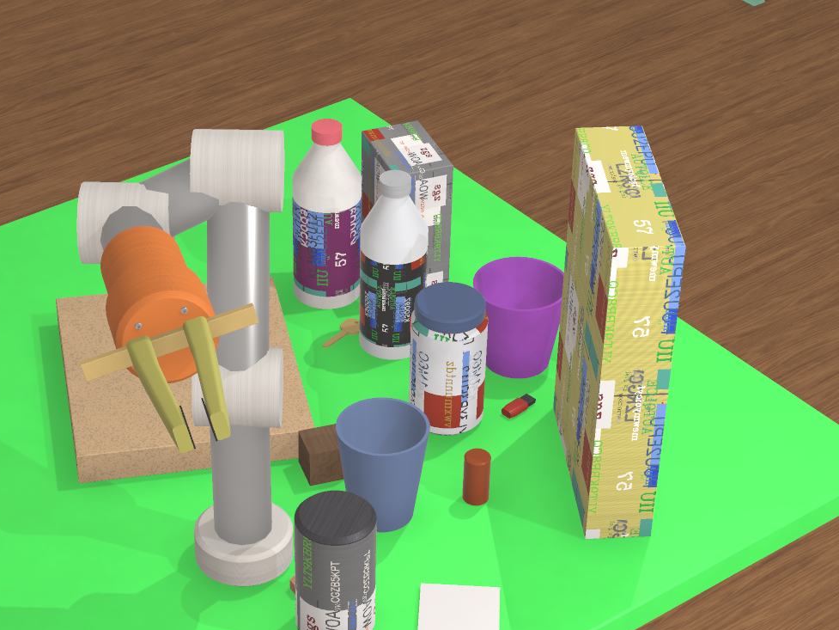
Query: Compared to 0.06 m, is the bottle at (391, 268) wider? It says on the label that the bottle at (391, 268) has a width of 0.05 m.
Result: no
